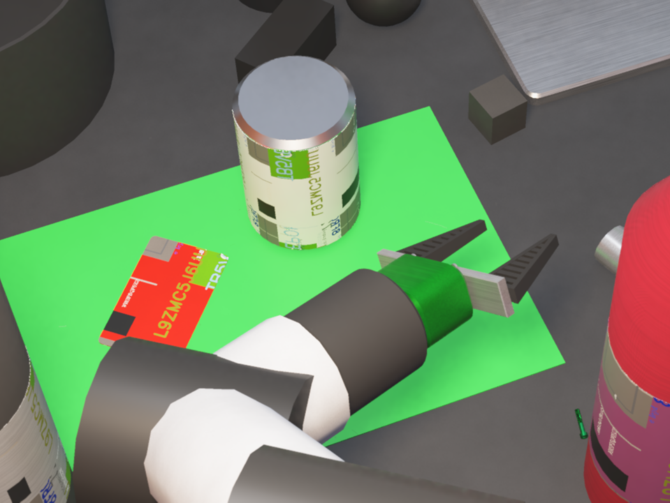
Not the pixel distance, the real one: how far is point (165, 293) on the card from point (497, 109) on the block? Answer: 249 mm
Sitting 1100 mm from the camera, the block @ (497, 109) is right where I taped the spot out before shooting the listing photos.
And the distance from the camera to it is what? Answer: 1100 mm
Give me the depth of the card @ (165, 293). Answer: 1058 mm
